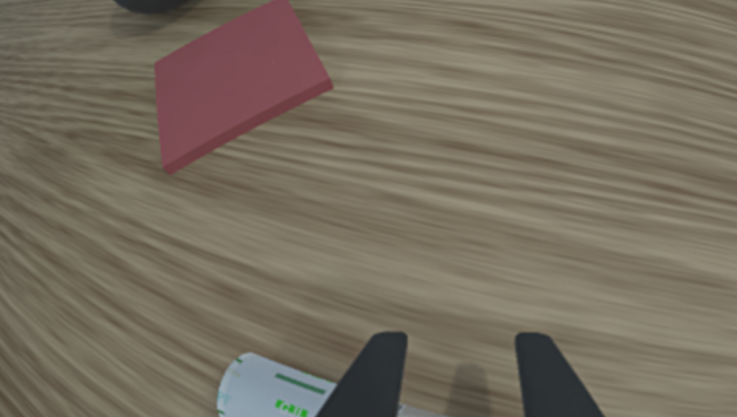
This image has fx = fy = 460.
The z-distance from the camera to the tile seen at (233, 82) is 7.2 inches.
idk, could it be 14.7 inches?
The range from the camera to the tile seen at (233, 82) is 7.2 inches.
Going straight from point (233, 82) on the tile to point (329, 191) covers 2.8 inches.
